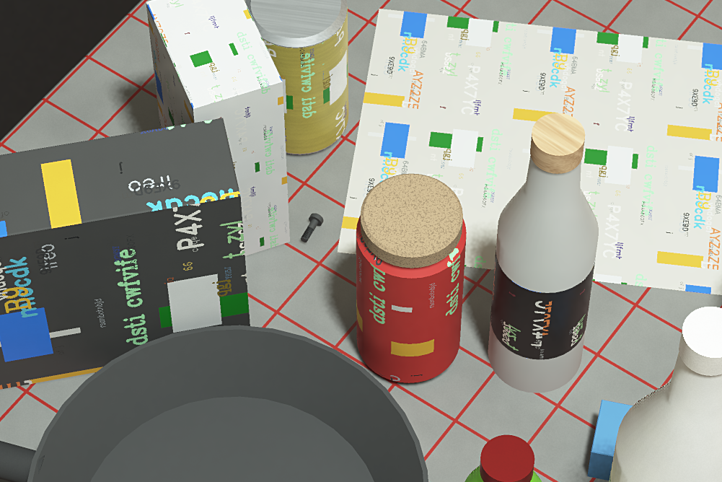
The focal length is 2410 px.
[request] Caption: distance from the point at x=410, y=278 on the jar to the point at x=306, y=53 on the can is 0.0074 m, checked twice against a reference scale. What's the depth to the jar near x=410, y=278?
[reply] About 1.42 m
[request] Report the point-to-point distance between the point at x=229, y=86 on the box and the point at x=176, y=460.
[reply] About 0.24 m
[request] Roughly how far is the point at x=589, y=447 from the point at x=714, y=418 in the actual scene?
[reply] About 0.27 m
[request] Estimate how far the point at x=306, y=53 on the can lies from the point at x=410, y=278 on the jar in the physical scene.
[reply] That 0.0074 m doesn't fit this picture. I'd estimate 0.19 m.
